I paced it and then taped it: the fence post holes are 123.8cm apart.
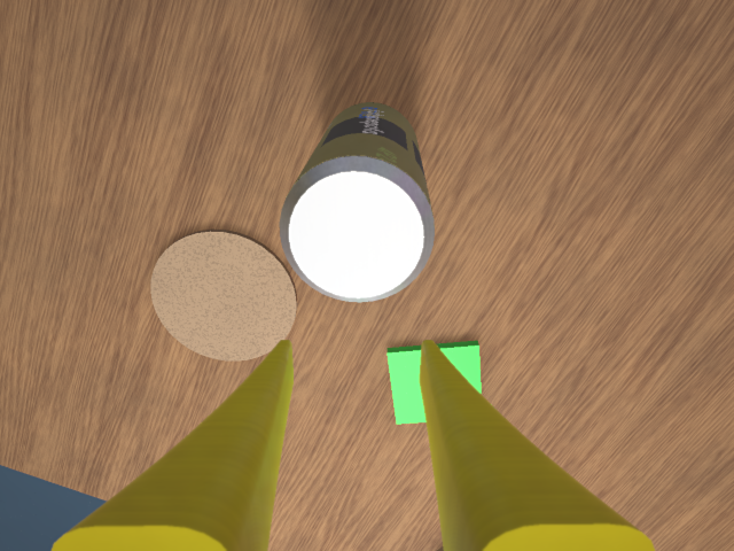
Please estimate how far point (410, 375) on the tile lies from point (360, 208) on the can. 20.6cm
